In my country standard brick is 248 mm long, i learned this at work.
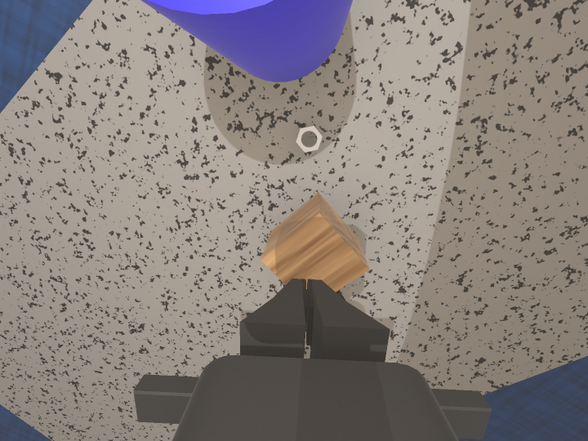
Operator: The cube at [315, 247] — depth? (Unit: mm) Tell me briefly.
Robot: Approximately 136 mm.
